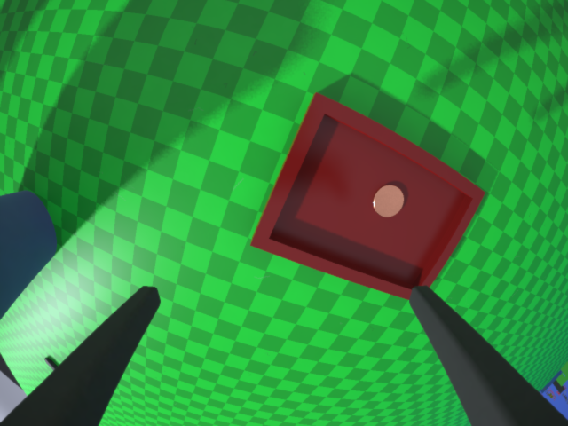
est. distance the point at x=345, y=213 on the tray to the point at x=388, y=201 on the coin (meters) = 0.025
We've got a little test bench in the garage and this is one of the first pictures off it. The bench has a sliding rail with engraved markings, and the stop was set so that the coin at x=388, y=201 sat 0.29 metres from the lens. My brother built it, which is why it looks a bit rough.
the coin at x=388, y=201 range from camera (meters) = 0.29
